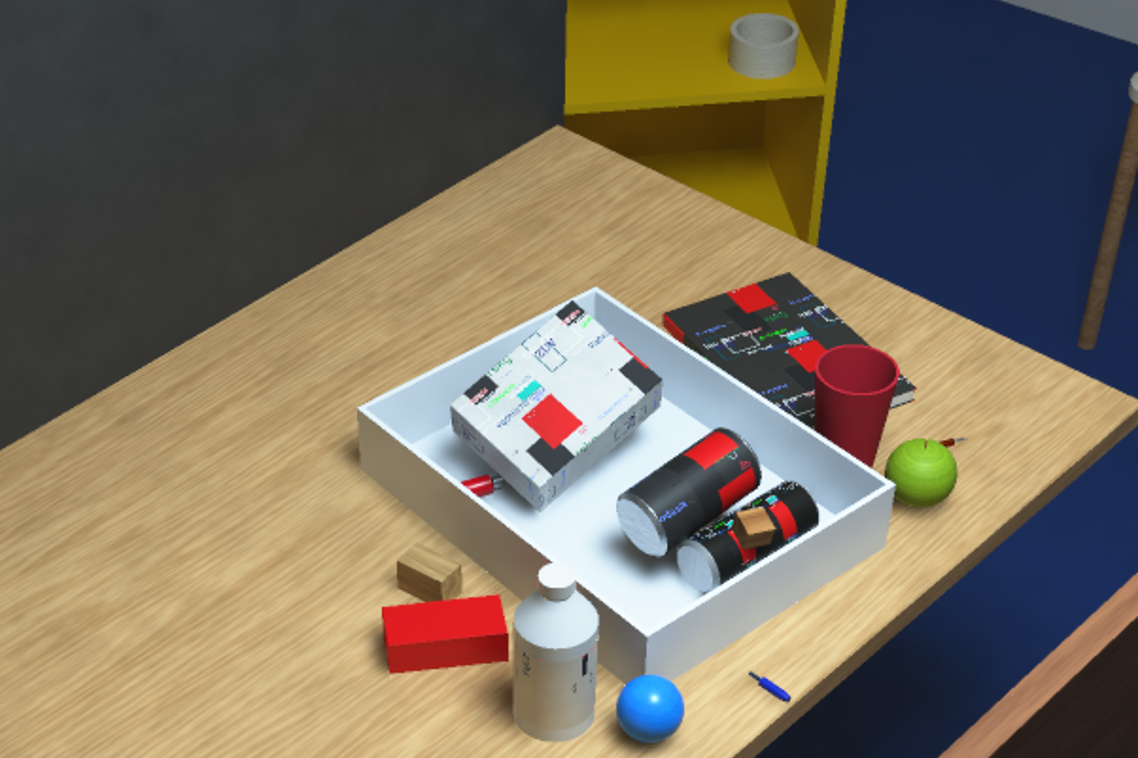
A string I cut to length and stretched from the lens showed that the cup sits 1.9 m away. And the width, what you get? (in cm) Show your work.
Depth ≈ 190.0 cm (your figure)
Endpoints: (815, 391), (888, 412)
Apparent size = √((888 − 815)² + (412 − 391)²) = 76 px
Focal length ≈ 2120 px
True size = depth × apparent size ÷ focal length = 190.0 × 76 ÷ 2120 = 6.8 cm
